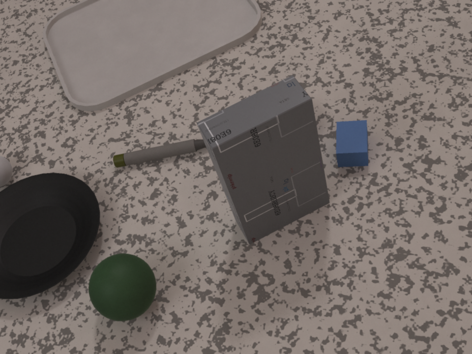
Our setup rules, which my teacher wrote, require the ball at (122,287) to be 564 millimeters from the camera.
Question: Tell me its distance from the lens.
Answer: 610 millimeters

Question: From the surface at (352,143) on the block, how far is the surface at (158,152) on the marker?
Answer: 227 millimeters

